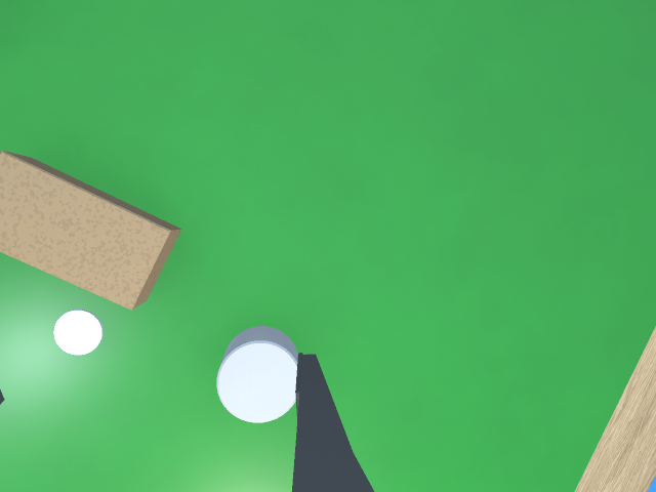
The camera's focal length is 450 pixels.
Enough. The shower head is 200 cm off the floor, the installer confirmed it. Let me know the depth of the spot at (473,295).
26.1 cm
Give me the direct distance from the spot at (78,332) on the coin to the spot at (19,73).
13.3 cm
